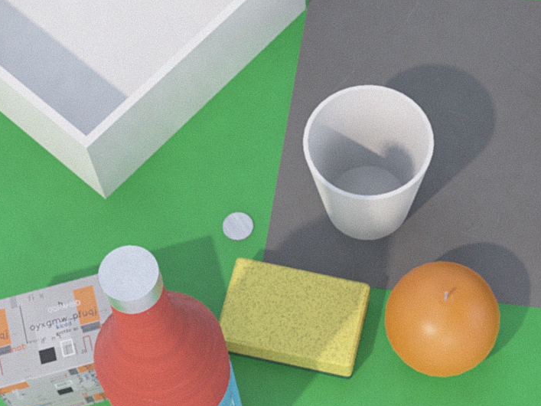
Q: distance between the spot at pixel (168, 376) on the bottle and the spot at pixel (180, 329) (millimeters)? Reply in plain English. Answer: Approximately 29mm.
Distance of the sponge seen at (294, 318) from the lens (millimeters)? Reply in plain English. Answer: The camera is 940mm from the sponge seen at (294, 318).
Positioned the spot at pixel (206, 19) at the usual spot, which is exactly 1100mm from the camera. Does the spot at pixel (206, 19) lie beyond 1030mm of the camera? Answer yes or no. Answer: yes
